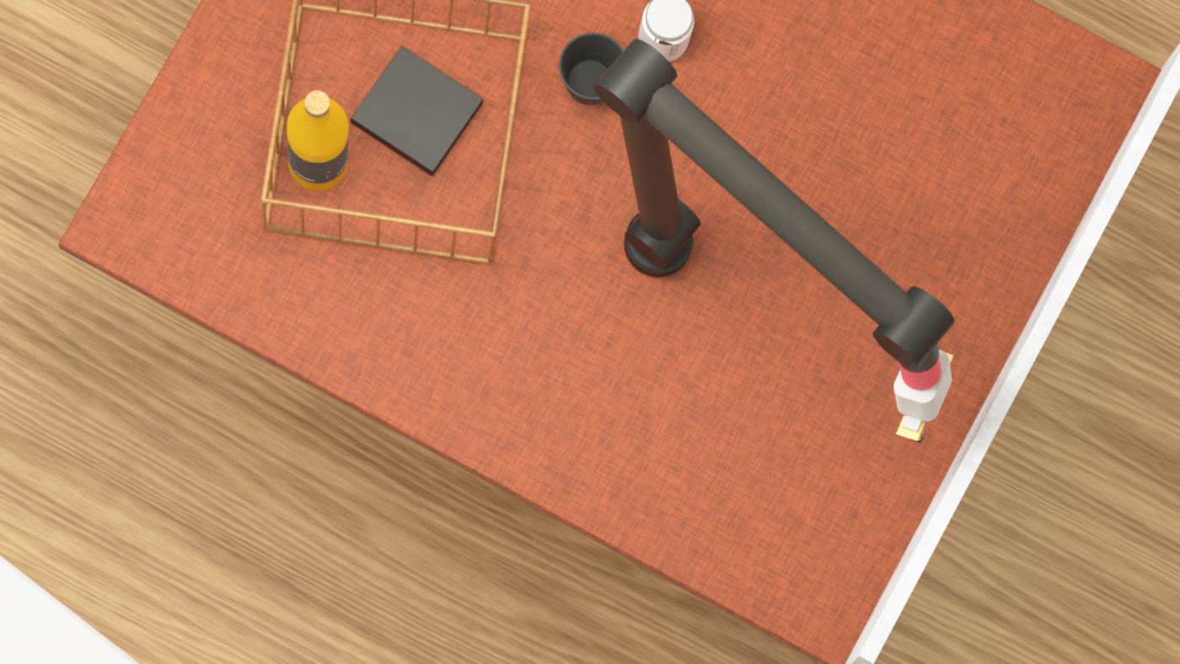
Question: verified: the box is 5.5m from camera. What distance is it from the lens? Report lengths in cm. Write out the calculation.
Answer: Depth ≈ 550.0 cm (your figure)
So the depth is 550.0 cm.
